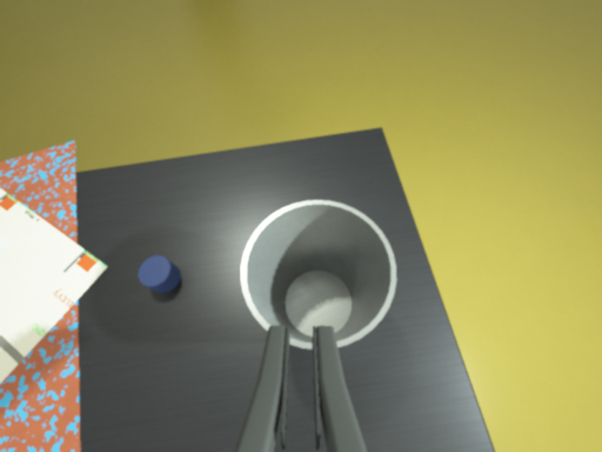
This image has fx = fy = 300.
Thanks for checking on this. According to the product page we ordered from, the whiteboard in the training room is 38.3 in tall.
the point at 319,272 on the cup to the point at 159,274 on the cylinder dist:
5.5 in
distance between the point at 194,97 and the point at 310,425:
64.3 in
